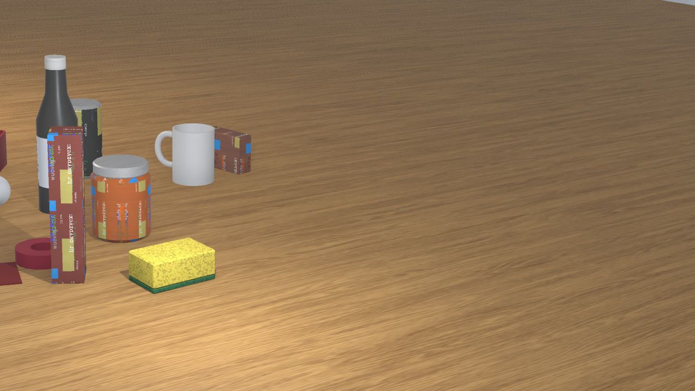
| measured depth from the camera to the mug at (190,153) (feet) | 6.1 |
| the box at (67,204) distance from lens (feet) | 4.7 |
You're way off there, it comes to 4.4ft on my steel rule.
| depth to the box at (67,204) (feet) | 4.4 |
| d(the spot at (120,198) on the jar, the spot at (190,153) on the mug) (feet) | 0.9 |
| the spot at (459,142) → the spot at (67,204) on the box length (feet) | 3.1 |
